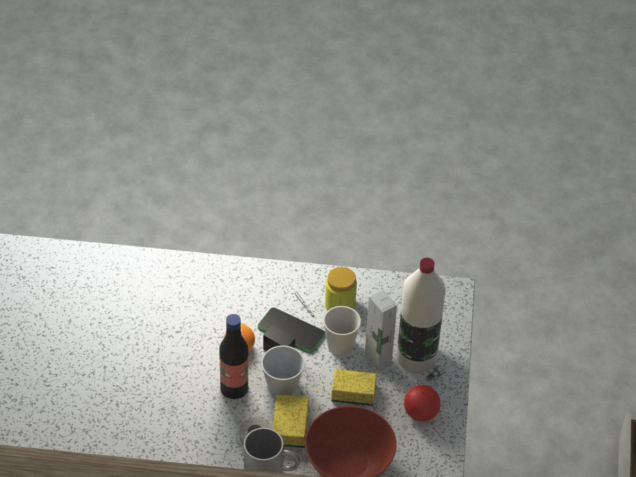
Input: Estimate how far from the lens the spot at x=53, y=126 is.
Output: About 5.2 metres.
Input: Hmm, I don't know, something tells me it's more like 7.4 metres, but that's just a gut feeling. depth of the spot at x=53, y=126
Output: About 5.2 metres.
